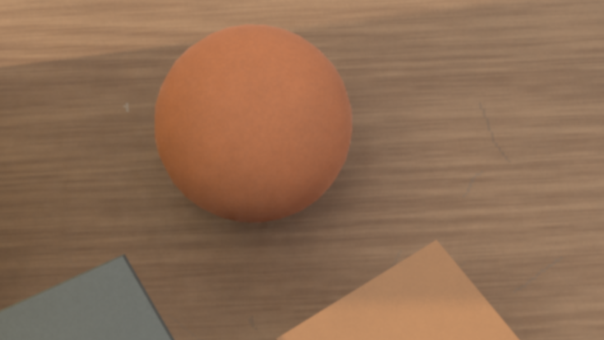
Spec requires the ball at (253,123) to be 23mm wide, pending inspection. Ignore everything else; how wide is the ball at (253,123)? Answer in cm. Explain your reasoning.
Depth ≈ 55.3 cm
Edges: (155, 123), (351, 123)
Span in pixels = 351 - 155 = 196 px
Focal length ≈ 2600 px
Actual span = depth · span in pixels / focal length = 55.3 · 196 / 2600 = 4.2 cm
